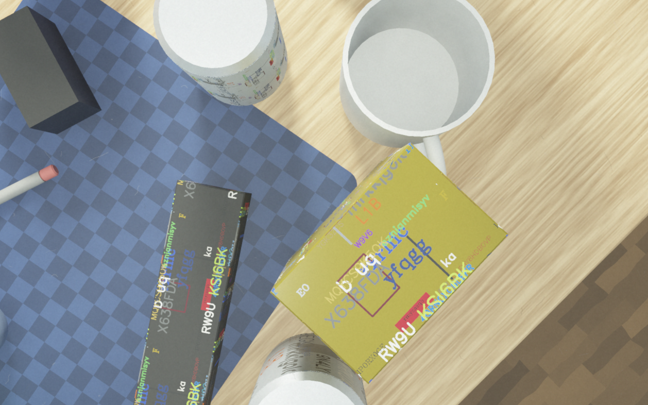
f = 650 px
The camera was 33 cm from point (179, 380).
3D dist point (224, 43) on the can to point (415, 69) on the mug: 12.8 cm
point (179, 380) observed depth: 33 cm
